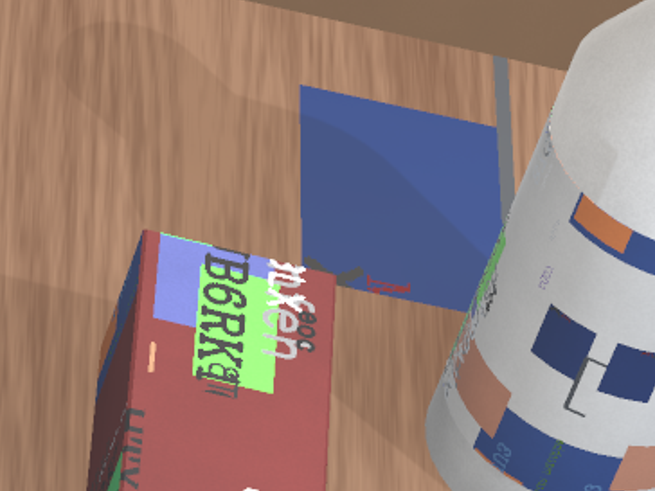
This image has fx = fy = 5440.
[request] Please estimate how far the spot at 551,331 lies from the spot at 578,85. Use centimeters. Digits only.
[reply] 5.9
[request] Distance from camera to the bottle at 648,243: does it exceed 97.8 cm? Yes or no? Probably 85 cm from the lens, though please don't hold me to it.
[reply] Yes.
